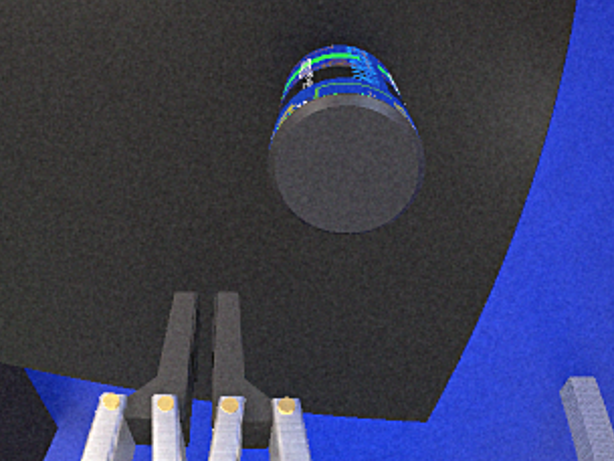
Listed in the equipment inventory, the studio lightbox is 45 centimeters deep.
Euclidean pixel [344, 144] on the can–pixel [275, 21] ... 12 centimeters
